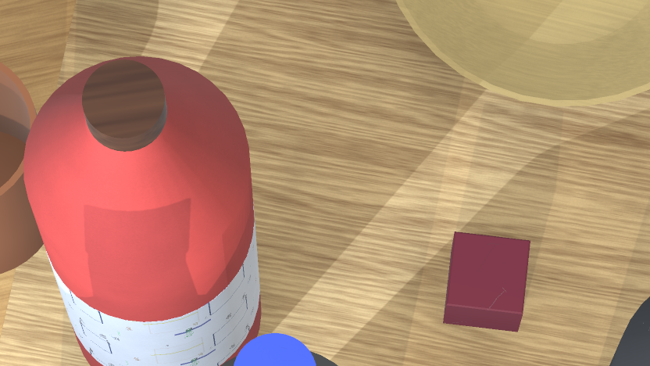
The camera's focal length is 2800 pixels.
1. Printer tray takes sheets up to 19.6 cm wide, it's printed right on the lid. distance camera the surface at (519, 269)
127.9 cm
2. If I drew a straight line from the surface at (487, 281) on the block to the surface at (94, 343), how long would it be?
18.4 cm
